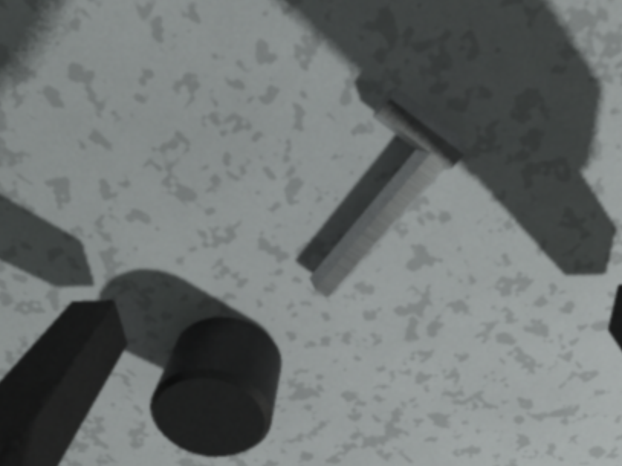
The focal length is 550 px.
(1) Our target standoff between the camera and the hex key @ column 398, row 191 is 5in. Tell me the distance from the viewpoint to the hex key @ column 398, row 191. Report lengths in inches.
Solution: 4.4in
